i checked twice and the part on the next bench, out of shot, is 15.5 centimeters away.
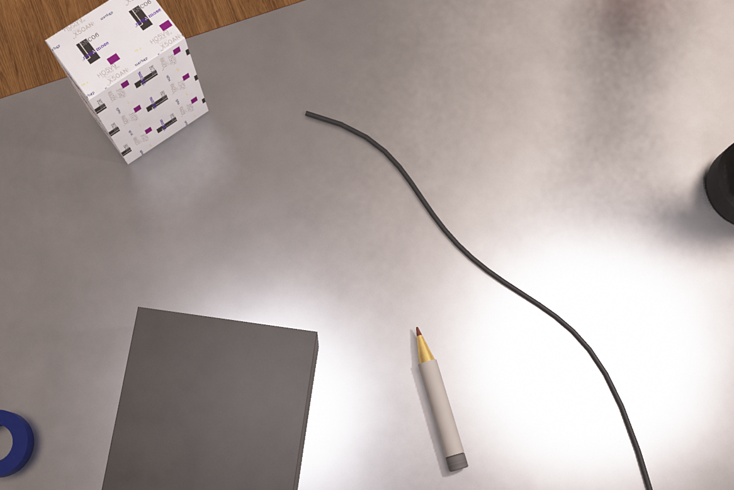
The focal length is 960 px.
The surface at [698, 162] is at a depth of 93.3 centimeters.
